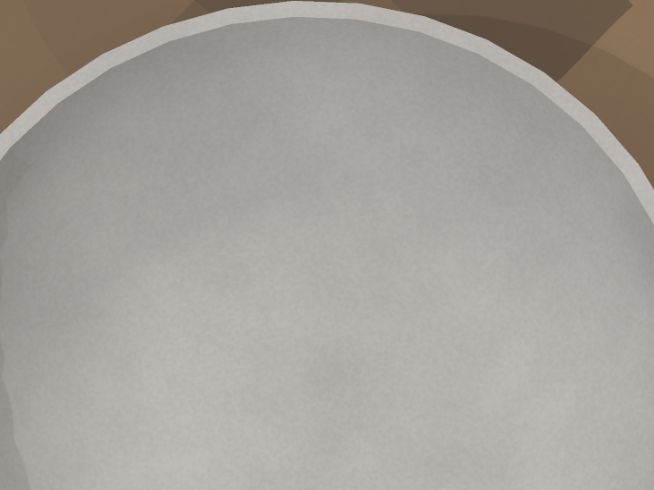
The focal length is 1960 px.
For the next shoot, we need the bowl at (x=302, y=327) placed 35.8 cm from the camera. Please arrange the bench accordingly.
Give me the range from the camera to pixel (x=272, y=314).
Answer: In camera coordinates, pixel (x=272, y=314) has a depth of 34.2 cm.
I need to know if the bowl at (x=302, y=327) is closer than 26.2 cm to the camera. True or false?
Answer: False
